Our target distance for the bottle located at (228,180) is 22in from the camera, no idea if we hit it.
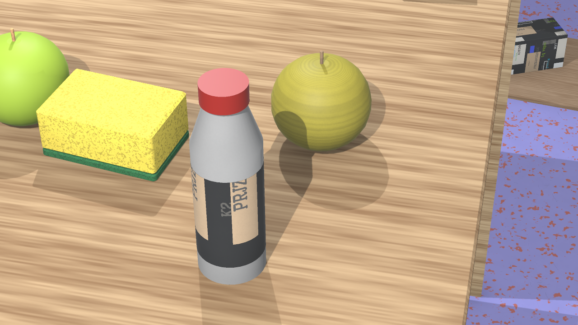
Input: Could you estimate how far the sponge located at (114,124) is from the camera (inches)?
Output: 32
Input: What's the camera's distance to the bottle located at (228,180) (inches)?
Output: 27
